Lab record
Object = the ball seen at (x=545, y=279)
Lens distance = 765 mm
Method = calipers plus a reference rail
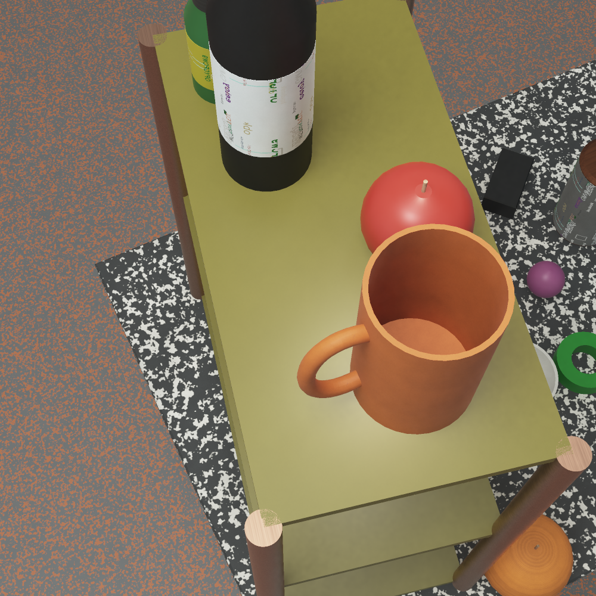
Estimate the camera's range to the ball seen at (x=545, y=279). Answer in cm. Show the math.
Distance = 76.5 cm, as given
Answer: 76.5 cm
